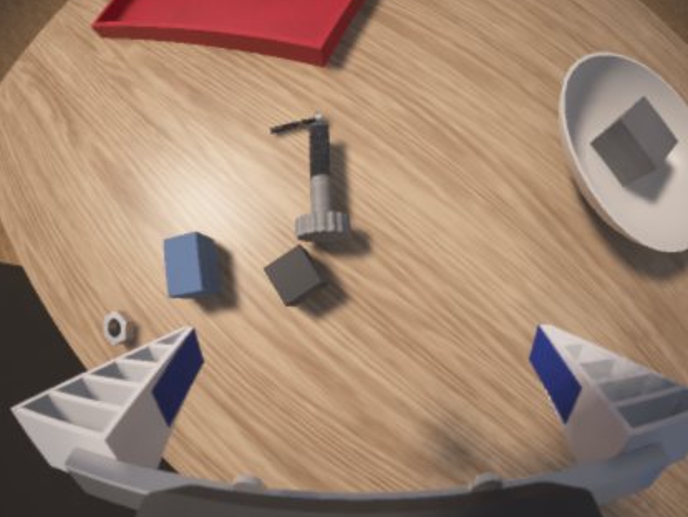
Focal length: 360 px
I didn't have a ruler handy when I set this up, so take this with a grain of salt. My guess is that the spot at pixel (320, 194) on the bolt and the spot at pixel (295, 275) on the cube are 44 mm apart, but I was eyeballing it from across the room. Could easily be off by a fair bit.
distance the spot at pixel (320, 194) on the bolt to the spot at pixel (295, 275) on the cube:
58 mm
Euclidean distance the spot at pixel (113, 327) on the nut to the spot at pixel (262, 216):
165 mm
